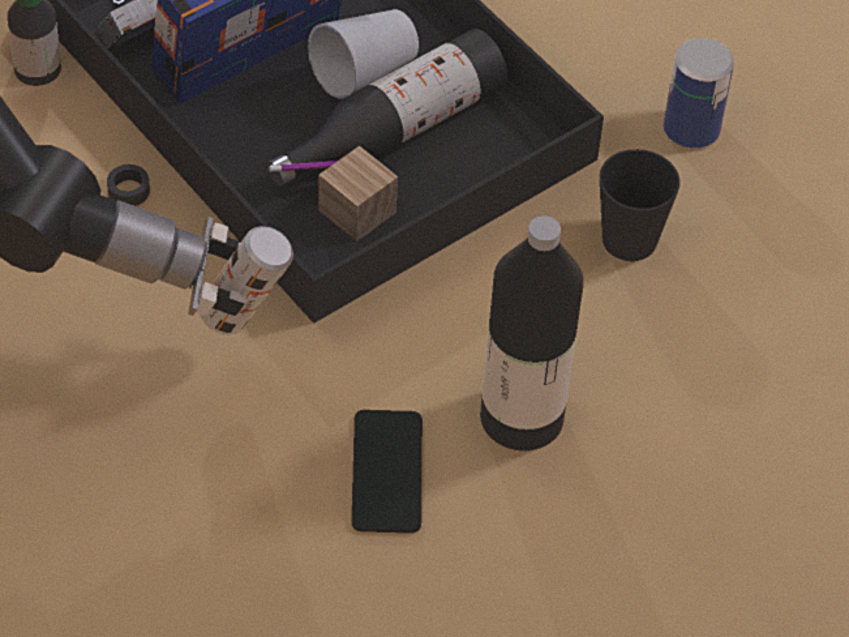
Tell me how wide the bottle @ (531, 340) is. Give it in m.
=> 0.08
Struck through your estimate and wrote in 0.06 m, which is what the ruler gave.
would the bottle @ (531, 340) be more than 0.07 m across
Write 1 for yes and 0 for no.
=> 0
